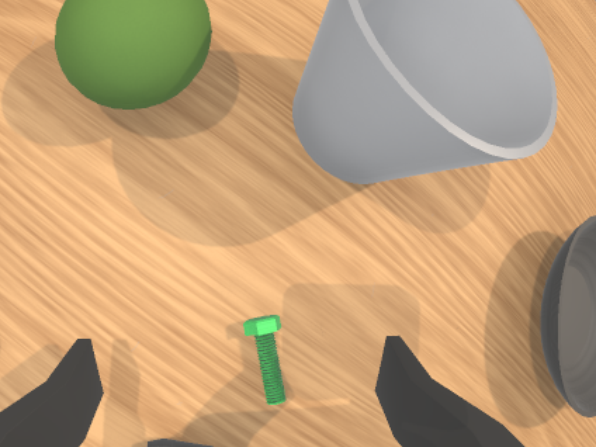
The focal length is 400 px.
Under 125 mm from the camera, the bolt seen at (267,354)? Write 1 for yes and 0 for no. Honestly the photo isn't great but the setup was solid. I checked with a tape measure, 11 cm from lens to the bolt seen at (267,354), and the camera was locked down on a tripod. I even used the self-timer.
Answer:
1
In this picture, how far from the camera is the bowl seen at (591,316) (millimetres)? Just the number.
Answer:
173
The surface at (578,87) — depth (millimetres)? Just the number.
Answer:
209
